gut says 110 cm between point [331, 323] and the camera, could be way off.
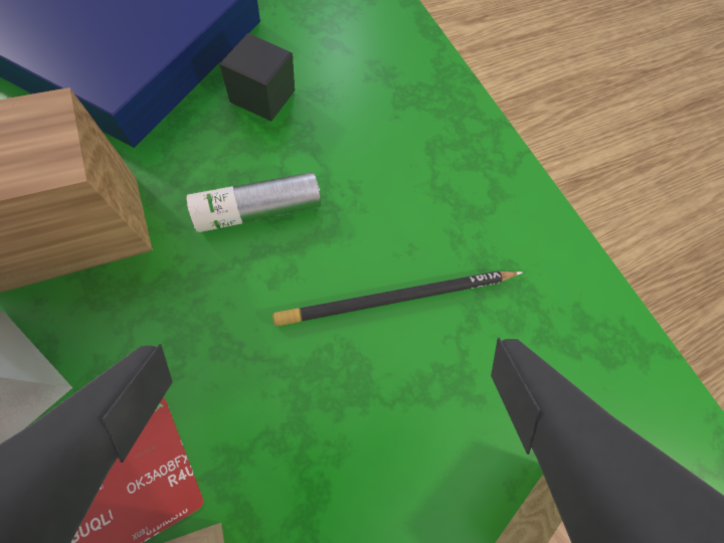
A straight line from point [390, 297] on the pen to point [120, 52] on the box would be 21.3 cm long.
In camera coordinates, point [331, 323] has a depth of 20.7 cm.
